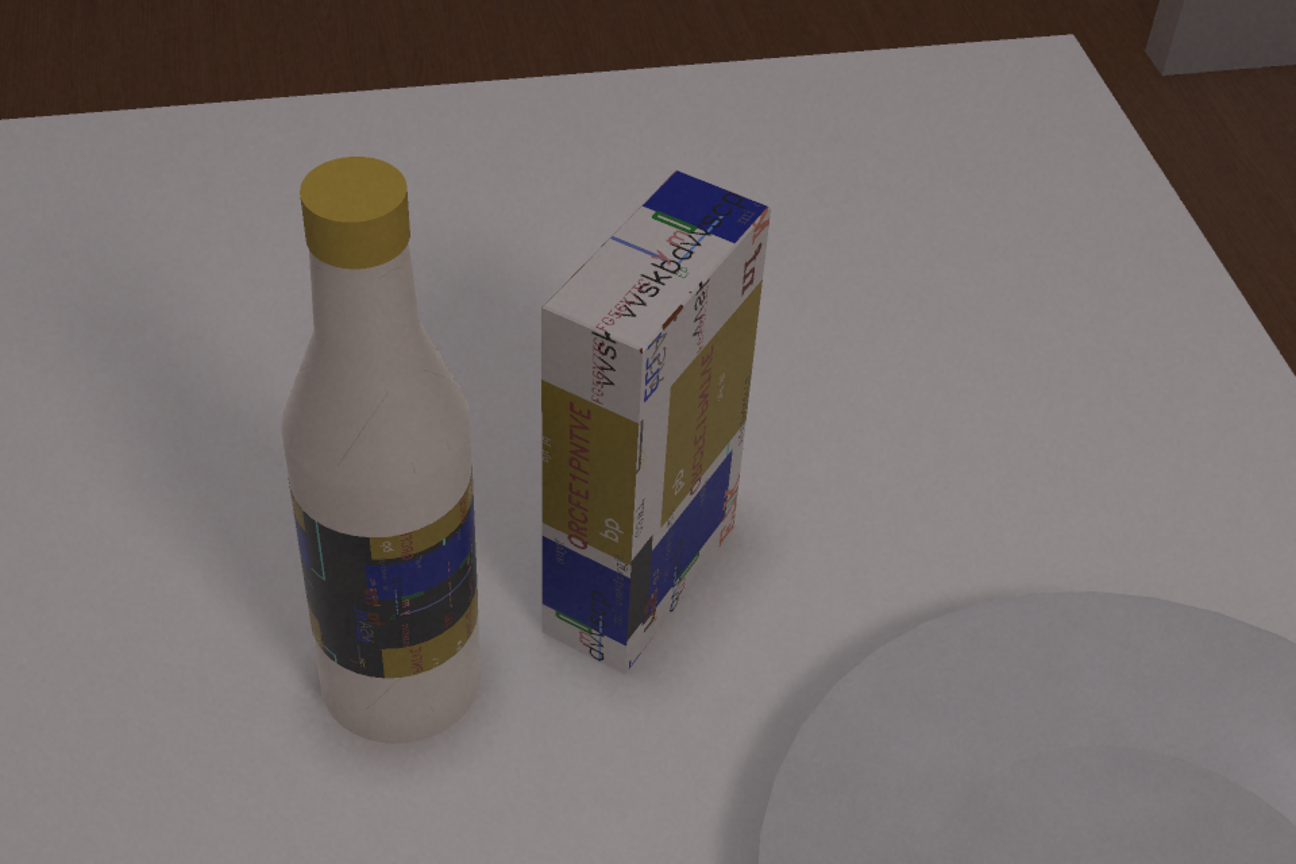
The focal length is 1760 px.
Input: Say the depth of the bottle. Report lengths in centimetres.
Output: 54.2
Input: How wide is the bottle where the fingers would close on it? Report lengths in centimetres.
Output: 5.8
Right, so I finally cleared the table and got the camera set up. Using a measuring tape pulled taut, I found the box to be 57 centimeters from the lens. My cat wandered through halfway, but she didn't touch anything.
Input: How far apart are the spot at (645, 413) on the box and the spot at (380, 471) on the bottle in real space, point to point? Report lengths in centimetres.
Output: 8.9
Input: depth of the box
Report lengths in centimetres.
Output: 57
